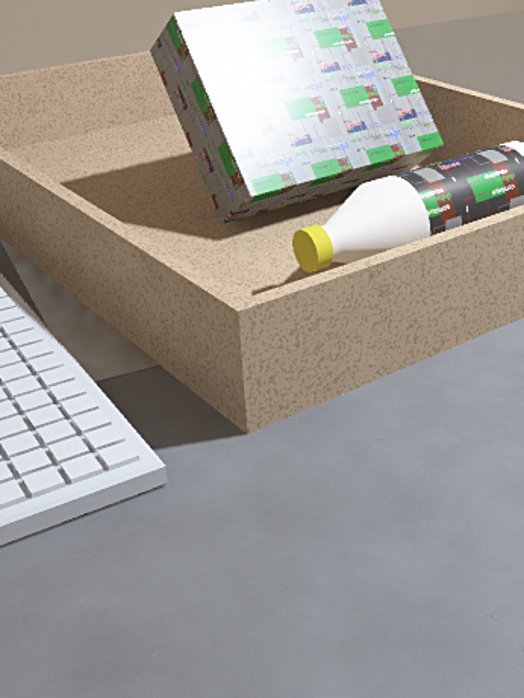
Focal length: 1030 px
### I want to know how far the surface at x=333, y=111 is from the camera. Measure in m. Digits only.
0.841

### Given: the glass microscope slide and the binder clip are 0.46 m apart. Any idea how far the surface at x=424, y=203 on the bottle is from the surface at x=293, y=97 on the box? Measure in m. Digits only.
0.181

